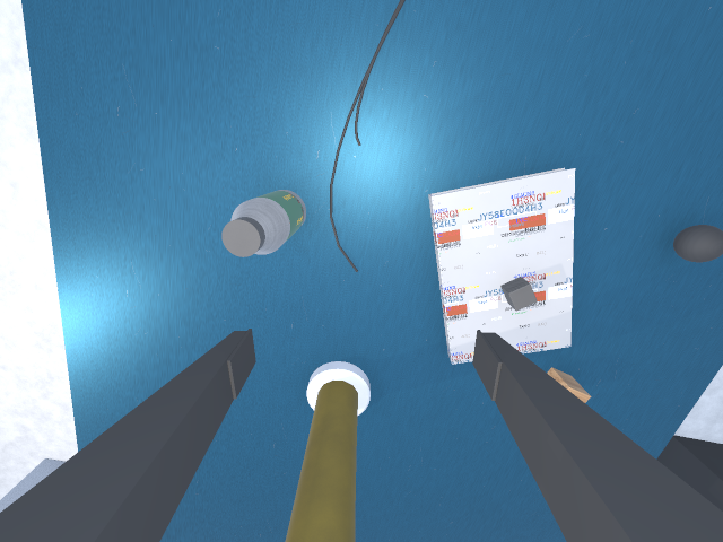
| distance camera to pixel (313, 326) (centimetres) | 42.9 |
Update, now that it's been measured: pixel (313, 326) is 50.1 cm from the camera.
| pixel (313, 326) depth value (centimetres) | 50.1 |
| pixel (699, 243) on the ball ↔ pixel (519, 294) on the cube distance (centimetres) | 23.3 |
